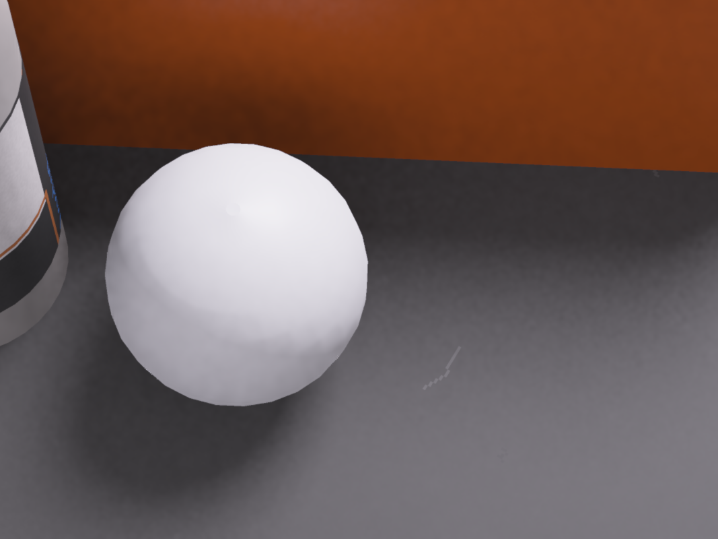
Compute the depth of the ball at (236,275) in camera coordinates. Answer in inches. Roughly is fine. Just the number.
13
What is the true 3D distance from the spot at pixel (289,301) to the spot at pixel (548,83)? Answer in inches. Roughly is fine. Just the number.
3
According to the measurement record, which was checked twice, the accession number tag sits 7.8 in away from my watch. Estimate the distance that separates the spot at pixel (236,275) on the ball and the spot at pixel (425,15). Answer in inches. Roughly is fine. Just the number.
3
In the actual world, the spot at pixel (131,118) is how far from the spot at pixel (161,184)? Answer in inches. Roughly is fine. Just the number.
2
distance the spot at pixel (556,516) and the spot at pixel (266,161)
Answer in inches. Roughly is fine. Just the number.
4
